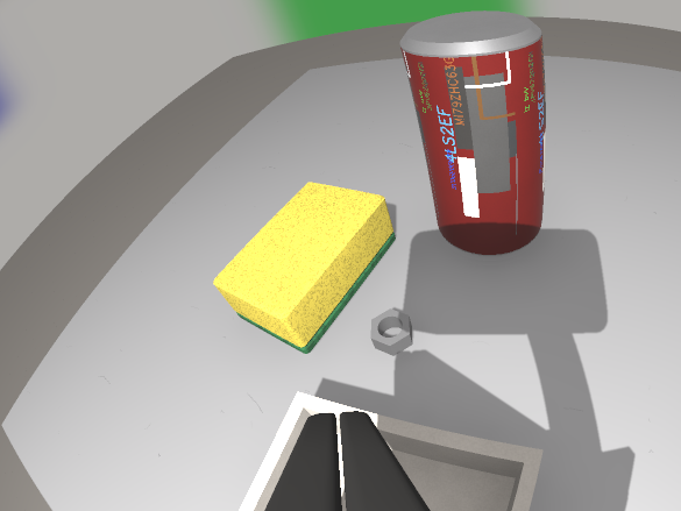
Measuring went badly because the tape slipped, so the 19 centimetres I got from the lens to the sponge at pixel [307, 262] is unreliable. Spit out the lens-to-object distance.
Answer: Estimated at 20 centimetres.
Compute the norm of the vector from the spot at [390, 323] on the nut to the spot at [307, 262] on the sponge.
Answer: Around 5 centimetres.
